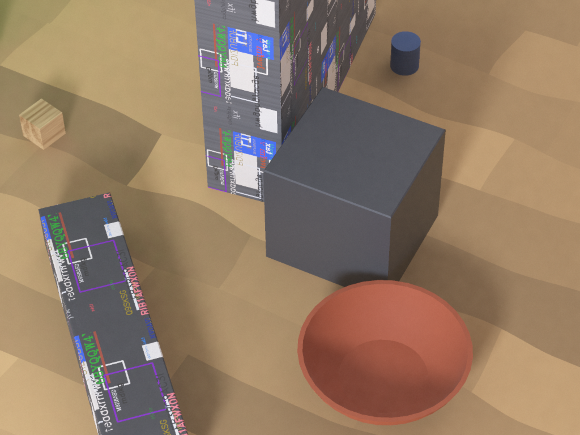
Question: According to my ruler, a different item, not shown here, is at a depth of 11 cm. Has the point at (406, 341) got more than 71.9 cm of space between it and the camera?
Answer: yes

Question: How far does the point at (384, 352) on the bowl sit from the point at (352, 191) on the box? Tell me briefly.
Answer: The distance is about 10.1 cm.

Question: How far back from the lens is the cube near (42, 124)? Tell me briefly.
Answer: I'd say 108.8 cm.

